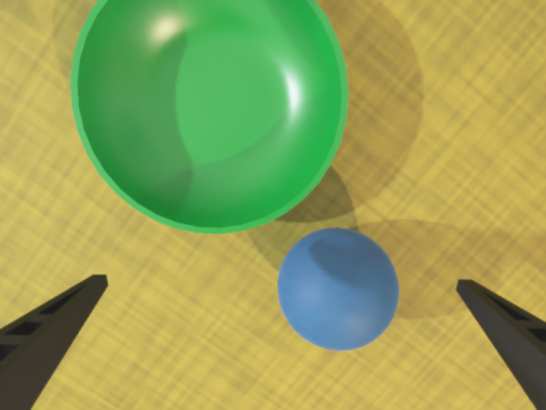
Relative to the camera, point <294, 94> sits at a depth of 17.6 cm.
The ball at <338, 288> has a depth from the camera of 14.4 cm.
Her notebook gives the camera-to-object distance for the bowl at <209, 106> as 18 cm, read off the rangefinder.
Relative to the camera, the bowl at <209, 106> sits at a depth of 18 cm.
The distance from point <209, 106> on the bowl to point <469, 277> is 17 cm.
